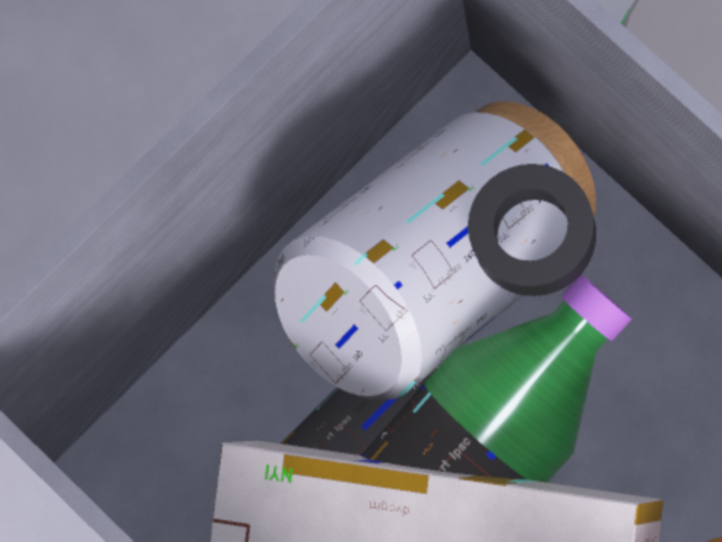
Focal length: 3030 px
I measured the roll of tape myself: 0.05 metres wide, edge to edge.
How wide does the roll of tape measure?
That's given as 0.05 metres.

